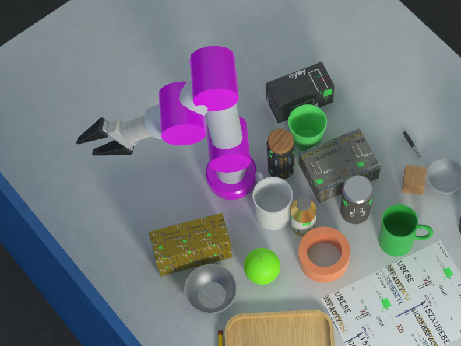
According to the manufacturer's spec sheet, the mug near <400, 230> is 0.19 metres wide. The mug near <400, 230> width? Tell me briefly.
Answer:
According to the information above, 0.19 metres.
